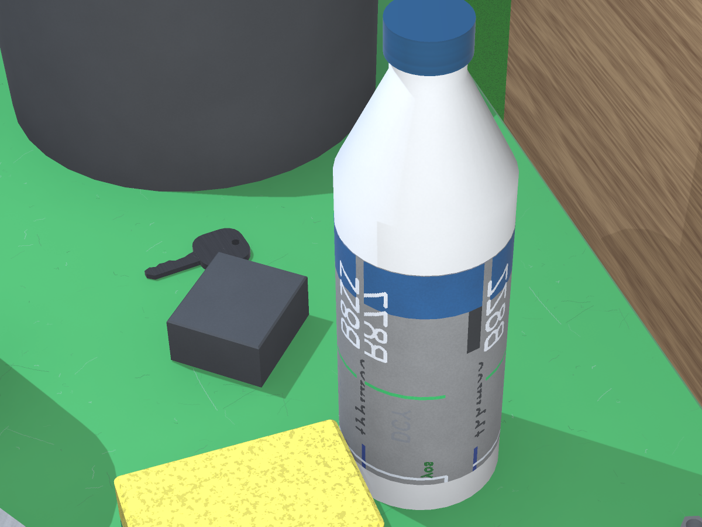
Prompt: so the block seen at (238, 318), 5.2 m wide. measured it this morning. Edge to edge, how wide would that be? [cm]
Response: About 5.2 centimeters, going by the photo. Is 5.2 m a typo?

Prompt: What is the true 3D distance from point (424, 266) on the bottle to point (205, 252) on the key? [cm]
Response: 21.7 centimeters

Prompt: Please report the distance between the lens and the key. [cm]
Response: 73.5 centimeters

